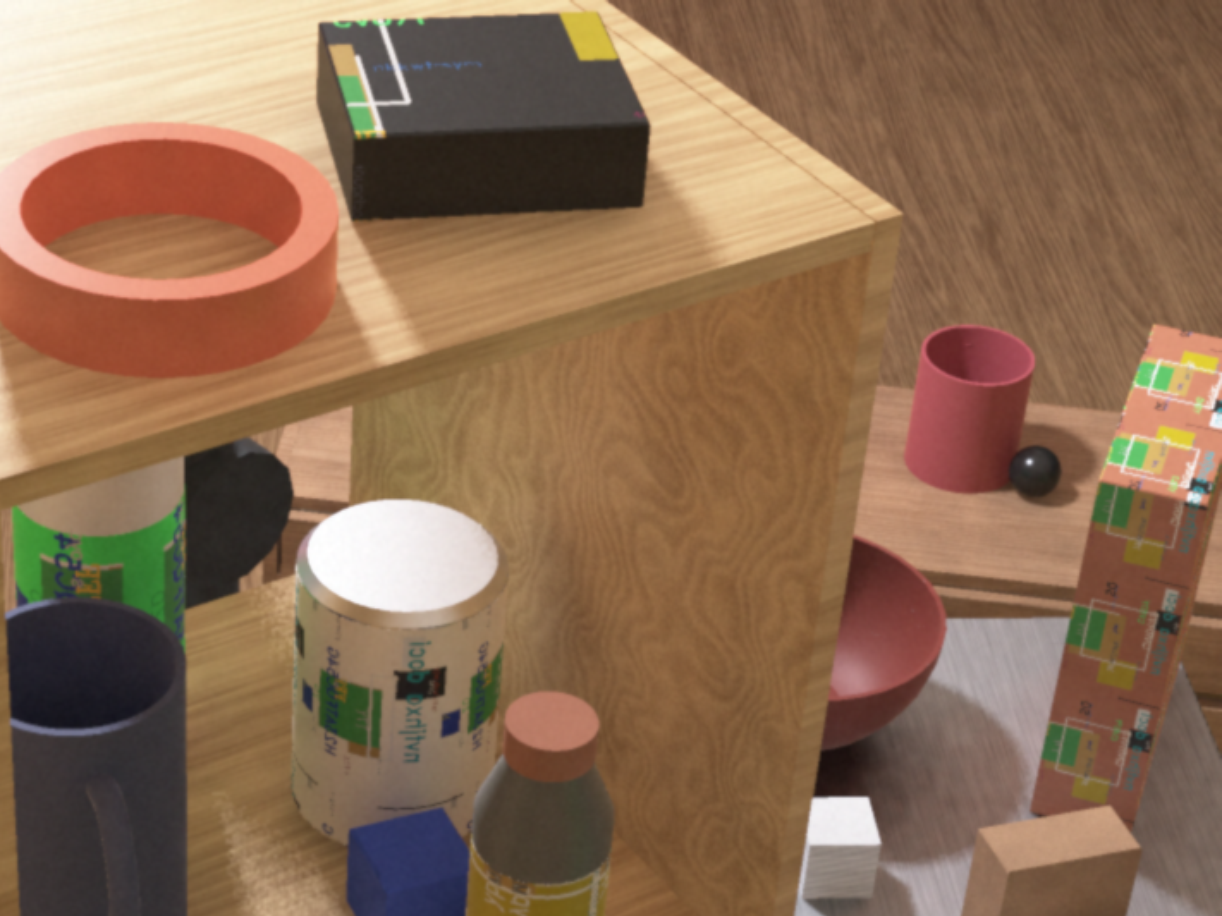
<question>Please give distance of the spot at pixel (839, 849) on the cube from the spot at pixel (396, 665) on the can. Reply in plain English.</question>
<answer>In the real scene, the spot at pixel (839, 849) on the cube and the spot at pixel (396, 665) on the can are separated by 549 mm, point to point.</answer>
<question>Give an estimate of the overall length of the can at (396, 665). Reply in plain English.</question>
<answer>The longest visible dimension of the can at (396, 665) is 112 mm.</answer>
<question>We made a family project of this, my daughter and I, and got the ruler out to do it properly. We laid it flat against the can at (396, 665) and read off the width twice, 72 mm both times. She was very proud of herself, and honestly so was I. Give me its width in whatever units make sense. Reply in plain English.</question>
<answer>The can at (396, 665) has a width of 72 mm.</answer>
